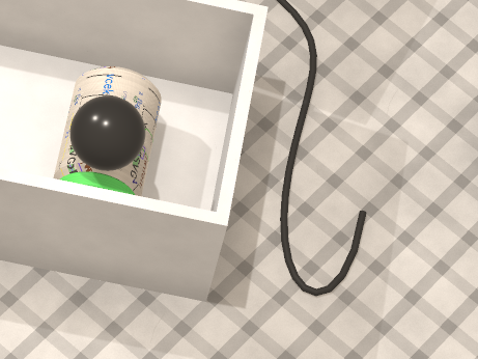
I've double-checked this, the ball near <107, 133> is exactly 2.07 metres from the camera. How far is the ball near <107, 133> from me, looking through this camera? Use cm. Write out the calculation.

Distance from the camera ~ 207.0 cm (given)
Answer: 207.0 cm
